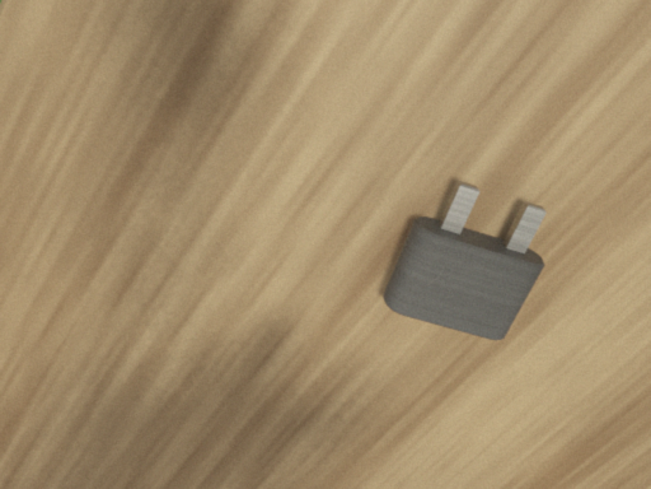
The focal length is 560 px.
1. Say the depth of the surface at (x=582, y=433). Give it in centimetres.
22.3 centimeters.
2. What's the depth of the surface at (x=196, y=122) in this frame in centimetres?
16.9 centimeters.
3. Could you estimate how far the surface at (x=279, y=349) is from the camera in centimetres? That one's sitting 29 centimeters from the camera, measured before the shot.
29 centimeters.
